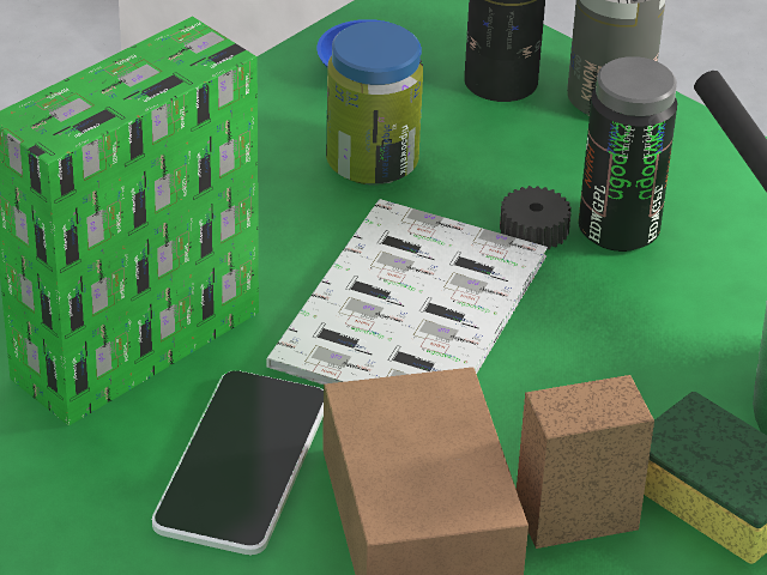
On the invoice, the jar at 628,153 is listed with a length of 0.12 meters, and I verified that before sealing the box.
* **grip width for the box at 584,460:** 0.07 meters
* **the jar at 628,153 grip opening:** 0.05 meters
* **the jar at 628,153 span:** 0.12 meters
